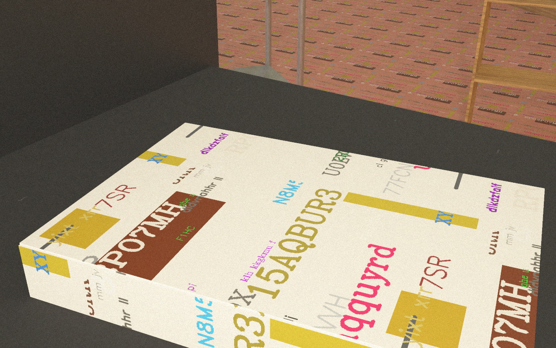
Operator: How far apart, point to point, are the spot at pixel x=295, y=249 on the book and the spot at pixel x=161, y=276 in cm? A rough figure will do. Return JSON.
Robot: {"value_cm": 7}
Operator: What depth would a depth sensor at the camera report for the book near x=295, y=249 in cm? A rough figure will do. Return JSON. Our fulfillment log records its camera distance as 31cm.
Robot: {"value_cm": 31}
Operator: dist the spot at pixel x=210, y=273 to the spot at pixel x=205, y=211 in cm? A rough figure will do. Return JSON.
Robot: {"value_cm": 6}
